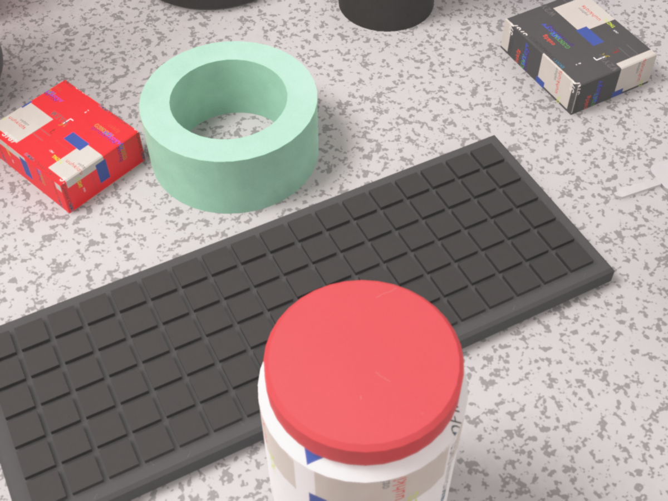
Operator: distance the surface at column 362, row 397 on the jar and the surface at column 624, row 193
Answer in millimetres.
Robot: My estimate is 329 millimeters.
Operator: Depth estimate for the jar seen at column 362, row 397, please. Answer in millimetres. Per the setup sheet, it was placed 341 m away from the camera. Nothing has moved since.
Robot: About 341 millimeters, going by the photo. Is 341 m a typo?
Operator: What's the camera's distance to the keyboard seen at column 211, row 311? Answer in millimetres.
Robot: Roughly 528 millimeters.
